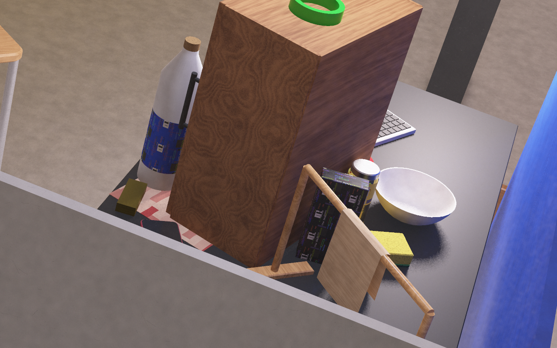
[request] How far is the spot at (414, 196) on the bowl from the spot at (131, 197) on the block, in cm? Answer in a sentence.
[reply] Taking depth into account, the spot at (414, 196) on the bowl and the spot at (131, 197) on the block are 64 centimetres apart.
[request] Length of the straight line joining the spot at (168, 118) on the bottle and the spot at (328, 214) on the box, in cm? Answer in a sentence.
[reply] Taking depth into account, the spot at (168, 118) on the bottle and the spot at (328, 214) on the box are 35 centimetres apart.
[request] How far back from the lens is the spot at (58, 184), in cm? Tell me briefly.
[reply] The camera depth at the spot at (58, 184) is 388 centimetres.
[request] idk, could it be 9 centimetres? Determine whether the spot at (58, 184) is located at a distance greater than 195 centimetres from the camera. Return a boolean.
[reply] True
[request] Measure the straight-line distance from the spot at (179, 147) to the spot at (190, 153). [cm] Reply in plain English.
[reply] Straight-line distance, the spot at (179, 147) to the spot at (190, 153): 11 centimetres.
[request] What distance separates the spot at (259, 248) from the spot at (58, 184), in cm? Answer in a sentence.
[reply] The distance from the spot at (259, 248) to the spot at (58, 184) is 176 centimetres.
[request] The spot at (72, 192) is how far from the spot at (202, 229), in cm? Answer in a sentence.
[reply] Measured in 3D, the distance from the spot at (202, 229) to the spot at (72, 192) is 163 centimetres.
